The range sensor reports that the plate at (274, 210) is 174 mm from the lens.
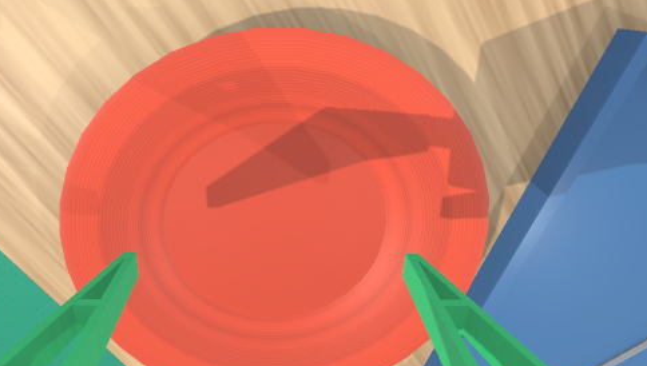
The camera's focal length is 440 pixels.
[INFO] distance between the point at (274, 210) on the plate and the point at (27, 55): 105 mm
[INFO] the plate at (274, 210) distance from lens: 174 mm
